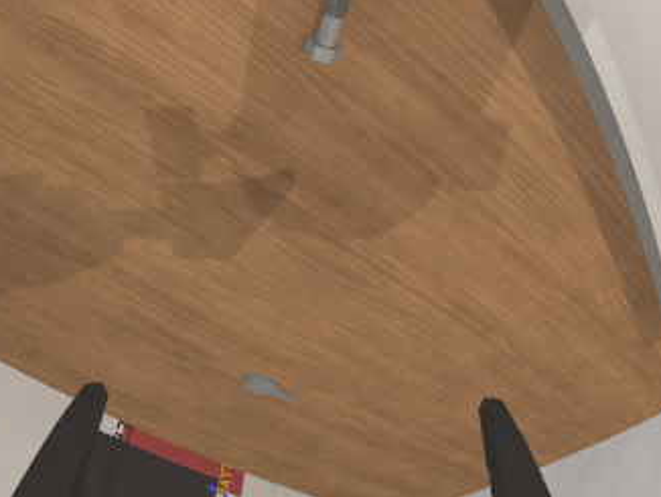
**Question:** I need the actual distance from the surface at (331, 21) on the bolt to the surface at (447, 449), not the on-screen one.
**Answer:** 15.1 in

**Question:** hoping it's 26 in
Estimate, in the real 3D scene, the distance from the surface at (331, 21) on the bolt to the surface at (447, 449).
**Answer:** 15.1 in

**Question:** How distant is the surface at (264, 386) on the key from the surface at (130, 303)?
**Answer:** 4.6 in

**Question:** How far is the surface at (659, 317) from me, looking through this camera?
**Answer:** 12.6 in

